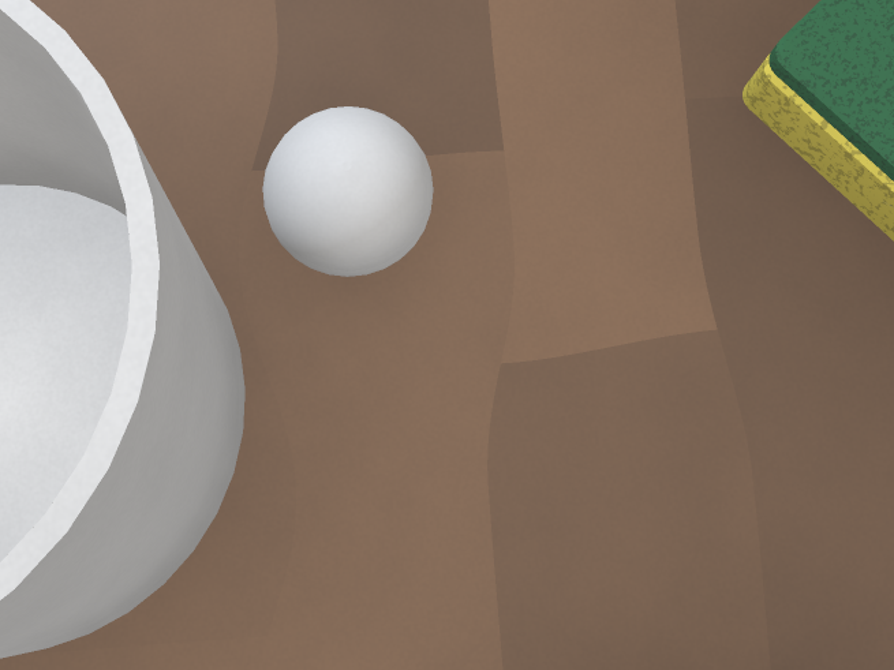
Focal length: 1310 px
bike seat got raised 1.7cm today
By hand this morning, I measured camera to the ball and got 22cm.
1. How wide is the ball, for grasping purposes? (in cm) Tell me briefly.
3cm
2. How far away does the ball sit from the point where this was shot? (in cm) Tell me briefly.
The stated value is 22cm.
